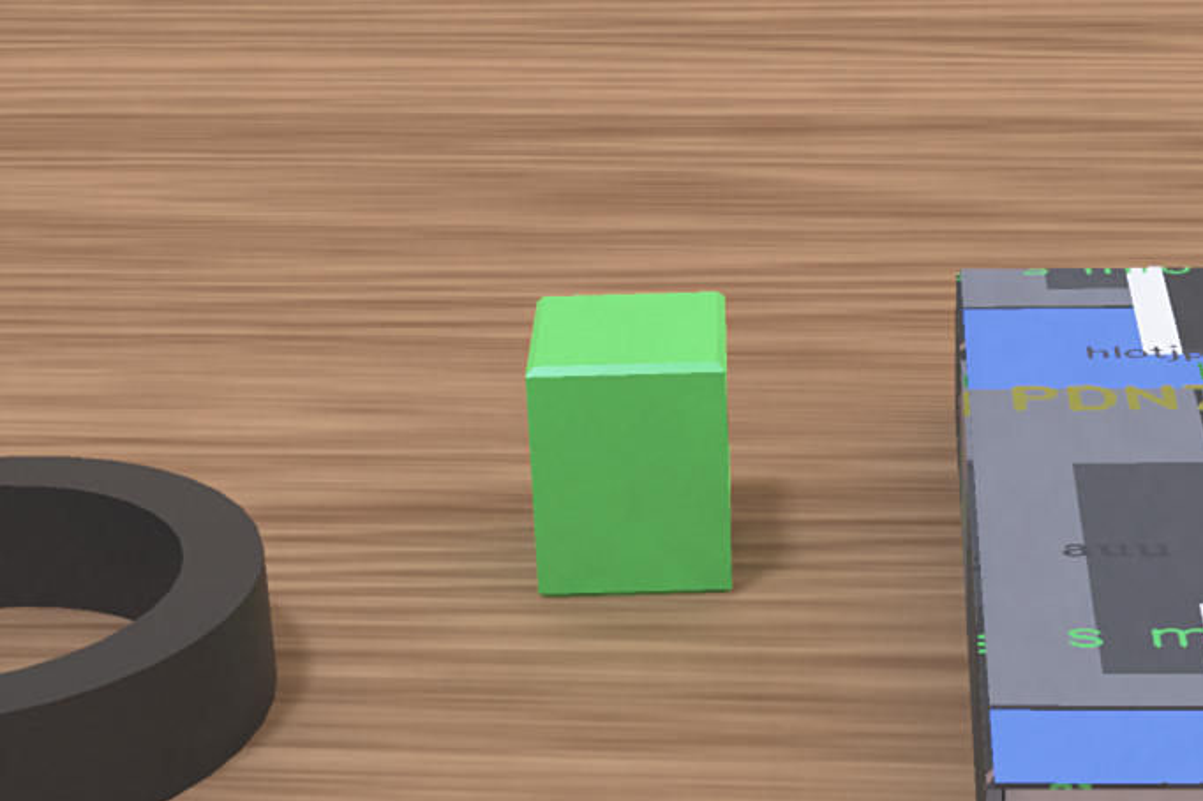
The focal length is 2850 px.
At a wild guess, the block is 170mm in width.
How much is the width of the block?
About 34mm across.
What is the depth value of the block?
About 498mm from the camera.
